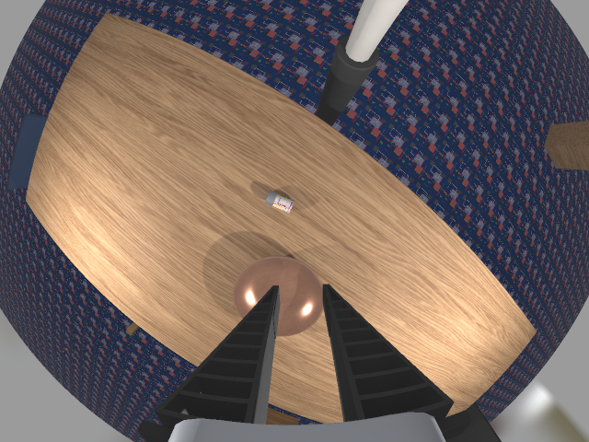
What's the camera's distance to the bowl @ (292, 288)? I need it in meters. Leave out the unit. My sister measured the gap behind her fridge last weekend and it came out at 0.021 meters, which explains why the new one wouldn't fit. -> 0.498
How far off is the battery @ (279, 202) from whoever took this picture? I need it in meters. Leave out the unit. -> 0.443
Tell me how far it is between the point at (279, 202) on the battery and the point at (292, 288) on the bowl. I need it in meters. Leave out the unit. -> 0.187
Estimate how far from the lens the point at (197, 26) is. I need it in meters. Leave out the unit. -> 1.193
